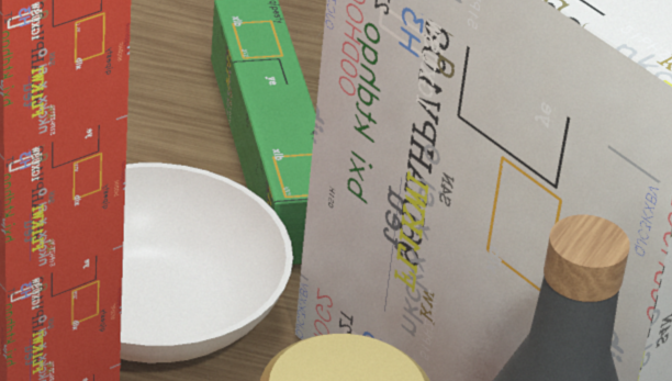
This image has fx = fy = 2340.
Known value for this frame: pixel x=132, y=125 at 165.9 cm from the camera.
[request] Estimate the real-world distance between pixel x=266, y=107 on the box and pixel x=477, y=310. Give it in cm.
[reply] 31.1 cm
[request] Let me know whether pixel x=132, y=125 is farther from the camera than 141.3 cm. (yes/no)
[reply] Yes
